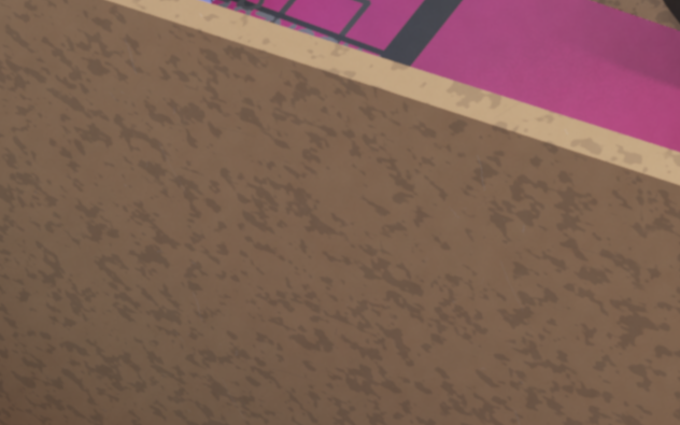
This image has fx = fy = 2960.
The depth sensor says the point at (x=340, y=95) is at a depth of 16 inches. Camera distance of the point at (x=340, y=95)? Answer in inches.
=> The stated value is 16 inches.
